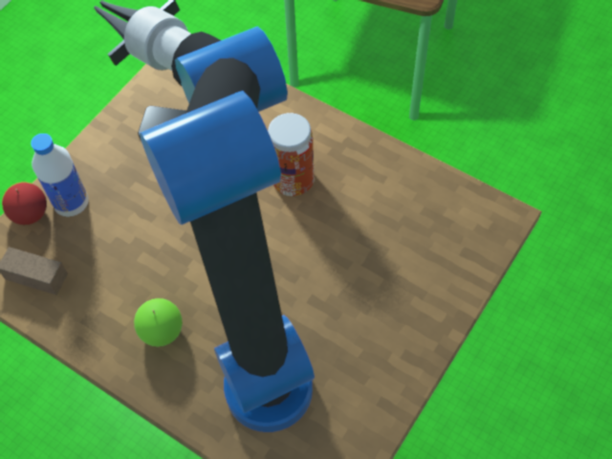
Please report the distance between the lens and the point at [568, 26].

The distance from the camera to the point at [568, 26] is 277 cm.

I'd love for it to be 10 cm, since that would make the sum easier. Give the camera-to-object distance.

The point at [568, 26] has a depth from the camera of 277 cm.

